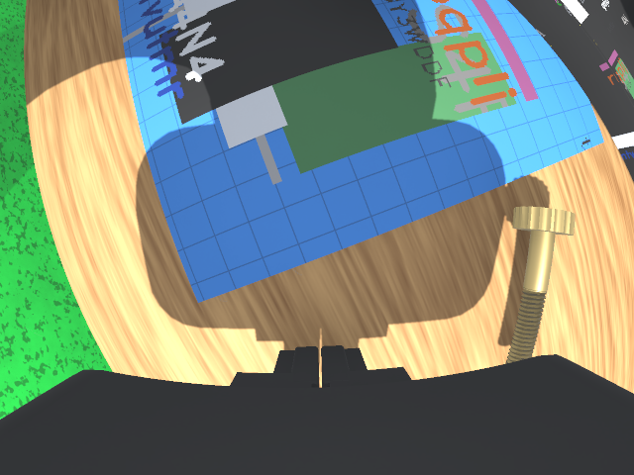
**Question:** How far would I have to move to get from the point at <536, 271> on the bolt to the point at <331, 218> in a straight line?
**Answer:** A string stretched from the point at <536, 271> on the bolt to the point at <331, 218> would measure 8.9 cm.

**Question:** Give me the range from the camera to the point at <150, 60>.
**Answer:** The depth at the point at <150, 60> is 11.5 cm.

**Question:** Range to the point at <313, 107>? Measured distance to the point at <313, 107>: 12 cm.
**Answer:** The point at <313, 107> sits 12 cm from the camera.

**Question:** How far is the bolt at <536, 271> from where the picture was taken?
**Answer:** The distance from the camera to the bolt at <536, 271> is 10.7 cm.

